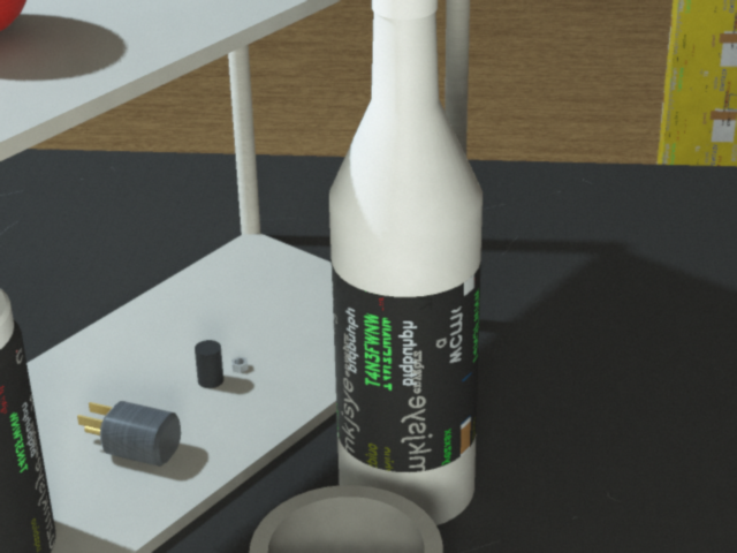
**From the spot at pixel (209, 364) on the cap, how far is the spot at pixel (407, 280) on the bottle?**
21.4 centimeters

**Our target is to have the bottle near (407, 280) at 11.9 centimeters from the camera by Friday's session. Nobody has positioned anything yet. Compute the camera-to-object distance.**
70.8 centimeters

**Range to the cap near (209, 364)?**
88.1 centimeters

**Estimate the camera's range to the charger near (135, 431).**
81.6 centimeters

